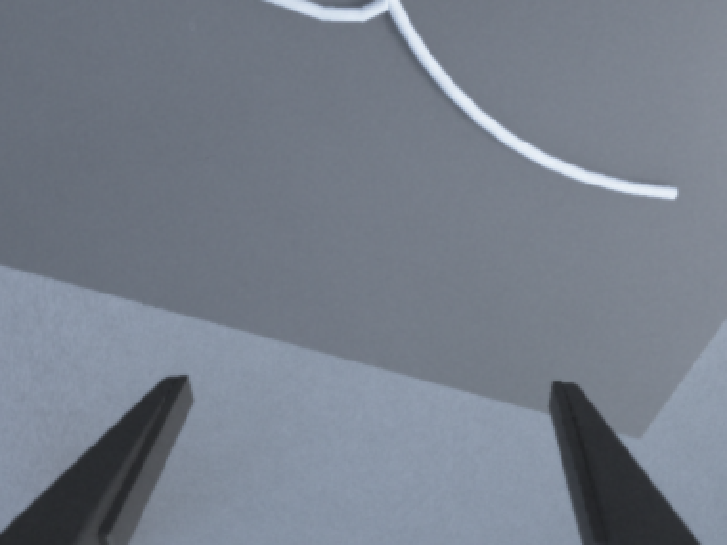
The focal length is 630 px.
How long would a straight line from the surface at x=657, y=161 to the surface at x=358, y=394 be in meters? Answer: about 1.202 m
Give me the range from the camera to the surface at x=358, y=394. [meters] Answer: about 1.485 m
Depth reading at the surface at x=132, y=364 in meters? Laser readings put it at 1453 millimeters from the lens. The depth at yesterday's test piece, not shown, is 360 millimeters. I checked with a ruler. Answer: 1.453 m
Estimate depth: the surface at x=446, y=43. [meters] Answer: about 0.316 m
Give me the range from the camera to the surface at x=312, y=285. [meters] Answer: about 0.406 m
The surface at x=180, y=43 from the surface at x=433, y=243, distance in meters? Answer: about 0.176 m
